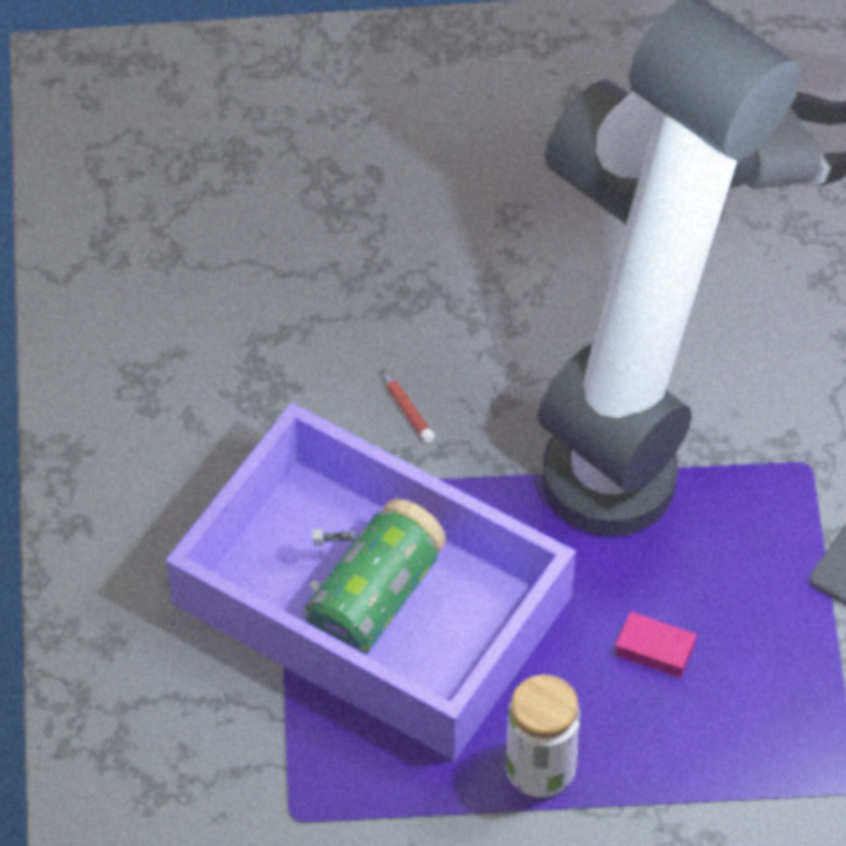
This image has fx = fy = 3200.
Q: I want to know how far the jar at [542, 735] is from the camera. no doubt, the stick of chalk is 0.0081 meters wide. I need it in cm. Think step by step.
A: Actual size ≈ 5.8 cm
Endpoints: (507, 735), (575, 737)
Apparent size = √((575 − 507)² + (737 − 735)²) = 68 px
Distance from the camera = focal length × actual size ÷ apparent size = 3200 × 5.8 ÷ 68 = 272.9 cm
